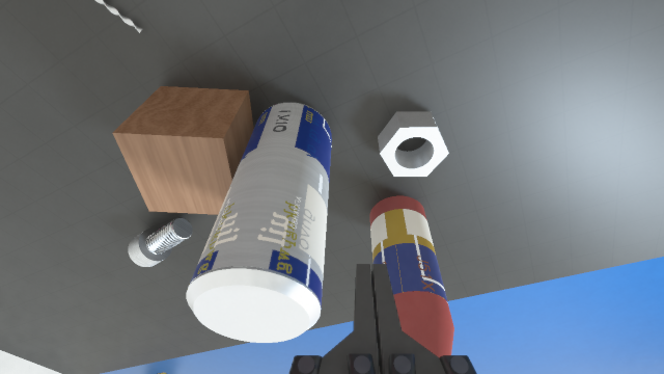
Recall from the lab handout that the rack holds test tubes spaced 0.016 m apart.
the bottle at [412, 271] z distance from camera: 0.21 m
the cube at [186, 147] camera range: 0.17 m
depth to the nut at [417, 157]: 0.23 m
